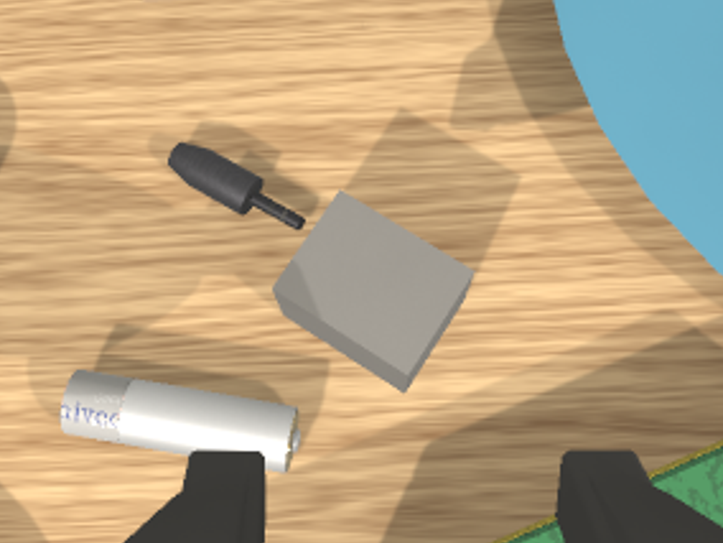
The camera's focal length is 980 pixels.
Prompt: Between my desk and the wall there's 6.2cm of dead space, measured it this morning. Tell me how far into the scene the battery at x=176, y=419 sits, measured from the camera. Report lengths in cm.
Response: 20.7cm

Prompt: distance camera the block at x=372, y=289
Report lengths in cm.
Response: 20.2cm

